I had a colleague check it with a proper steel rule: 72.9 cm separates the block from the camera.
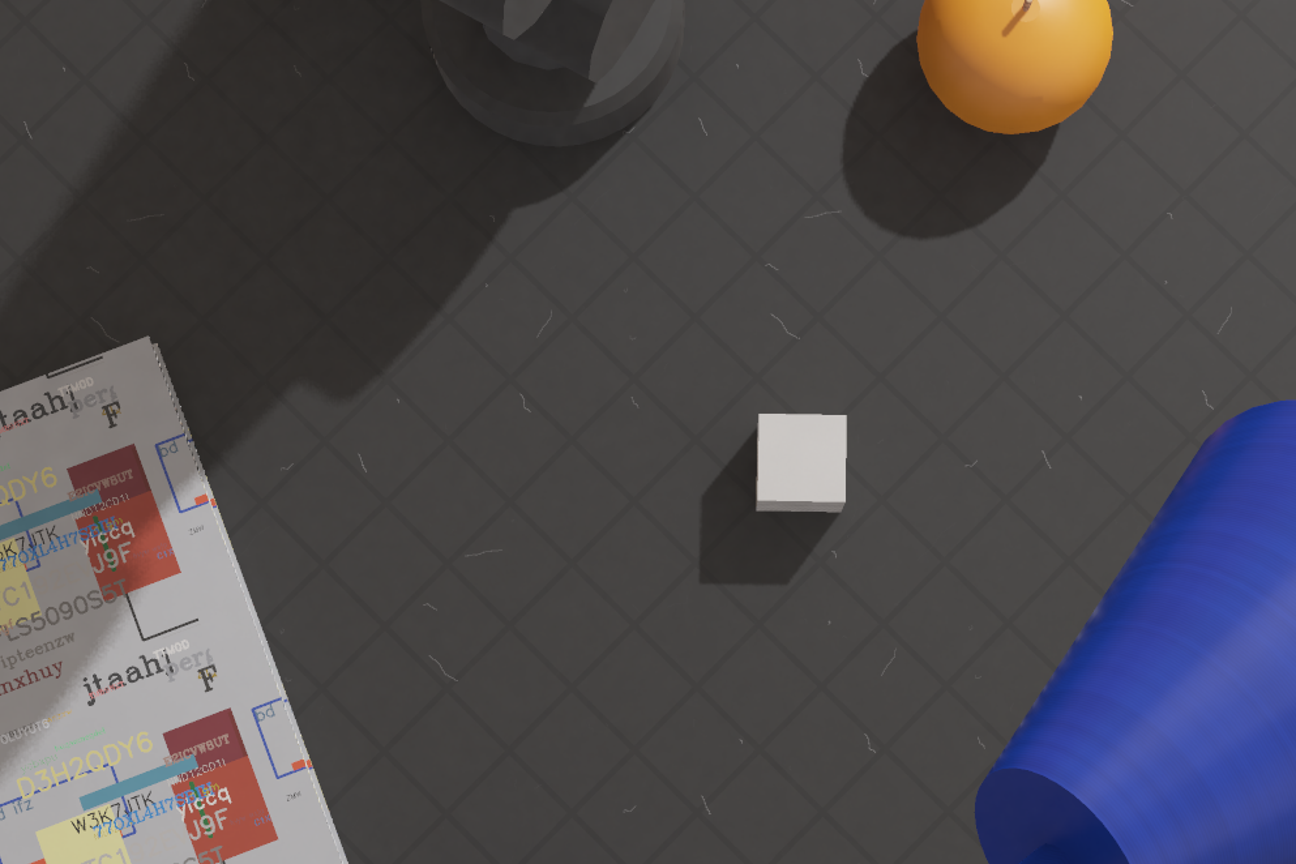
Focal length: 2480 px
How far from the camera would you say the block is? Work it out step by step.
Distance = 72.9 cm (your figure)
There's nothing to calculate: the depth is 72.9 cm.
